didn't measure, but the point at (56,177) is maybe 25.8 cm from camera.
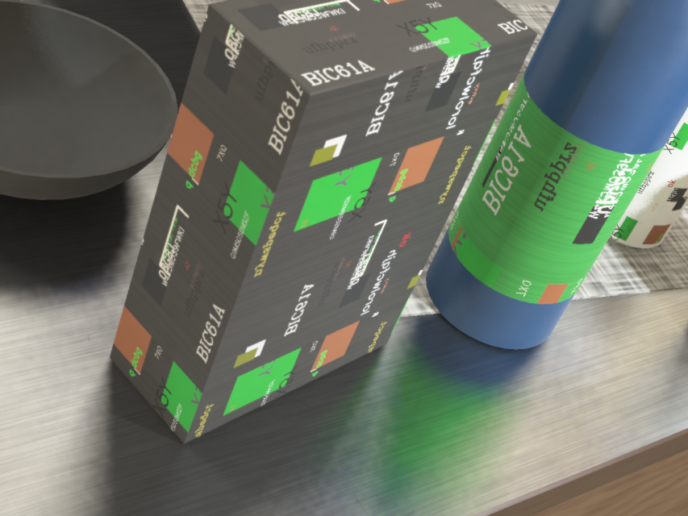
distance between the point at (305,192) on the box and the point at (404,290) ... 16.7 cm
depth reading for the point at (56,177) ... 66 cm
